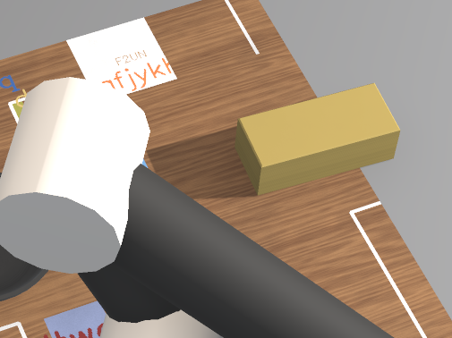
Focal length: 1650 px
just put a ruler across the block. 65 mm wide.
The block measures 65 mm across.
